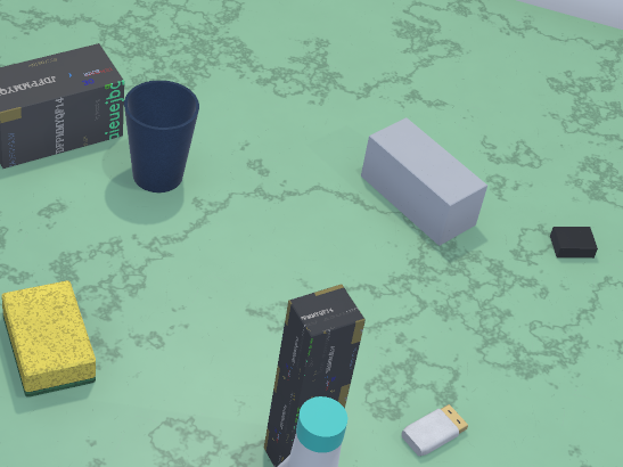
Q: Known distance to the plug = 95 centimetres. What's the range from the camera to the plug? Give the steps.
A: Distance ≈ 95.0 cm (your figure)
No estimate is needed, so the answer is 95.0 cm.
